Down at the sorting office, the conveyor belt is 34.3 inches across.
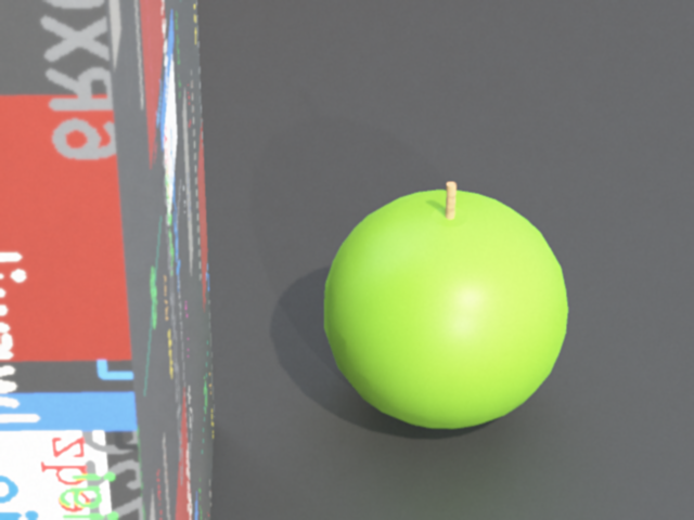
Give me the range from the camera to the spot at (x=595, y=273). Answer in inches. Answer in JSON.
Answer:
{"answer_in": 22.4}
